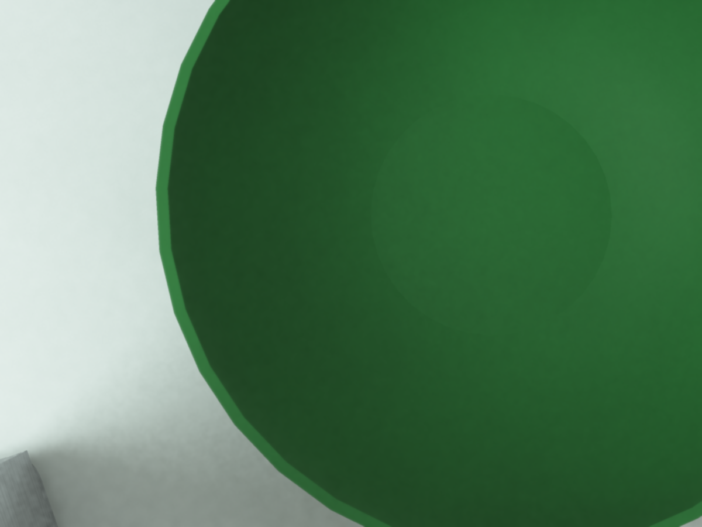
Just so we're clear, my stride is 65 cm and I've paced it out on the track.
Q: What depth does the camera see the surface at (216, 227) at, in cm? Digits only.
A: 32.2
